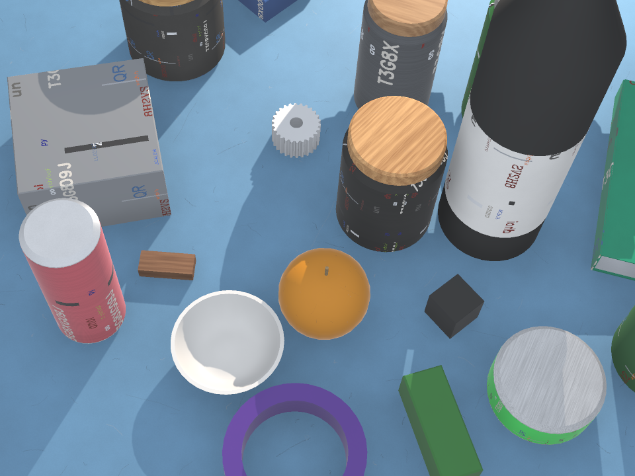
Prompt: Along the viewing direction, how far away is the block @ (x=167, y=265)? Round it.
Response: 0.77 meters

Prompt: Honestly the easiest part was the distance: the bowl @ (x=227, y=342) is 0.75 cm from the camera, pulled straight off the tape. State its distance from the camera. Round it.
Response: It looks closer to 0.75 meters, so I'd double-check that 0.75 cm.

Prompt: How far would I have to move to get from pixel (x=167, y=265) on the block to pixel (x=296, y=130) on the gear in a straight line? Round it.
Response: 0.16 meters

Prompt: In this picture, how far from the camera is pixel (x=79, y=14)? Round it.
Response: 0.91 meters

